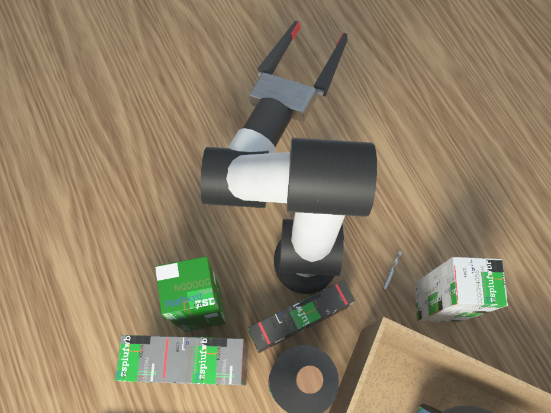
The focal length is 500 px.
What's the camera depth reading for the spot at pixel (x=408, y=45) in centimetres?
~110.3 centimeters.
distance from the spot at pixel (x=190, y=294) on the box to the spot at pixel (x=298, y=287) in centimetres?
~25.2 centimeters.
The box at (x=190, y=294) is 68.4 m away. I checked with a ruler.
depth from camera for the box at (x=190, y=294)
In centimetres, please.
About 68.4 centimeters, going by the photo. Is 68.4 m a typo?
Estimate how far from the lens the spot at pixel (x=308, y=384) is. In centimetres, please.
~56.5 centimeters.
